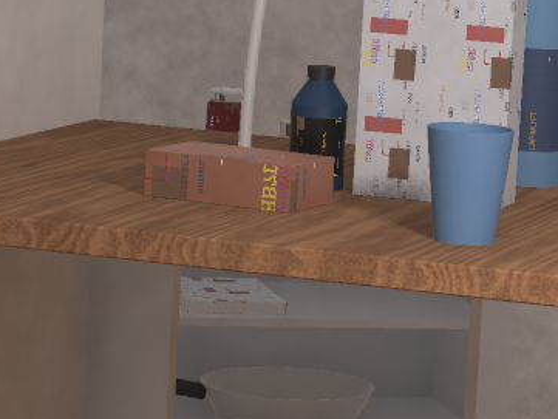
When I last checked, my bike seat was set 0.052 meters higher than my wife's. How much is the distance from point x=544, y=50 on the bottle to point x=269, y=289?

0.97 meters

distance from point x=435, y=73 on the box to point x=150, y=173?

0.32 meters

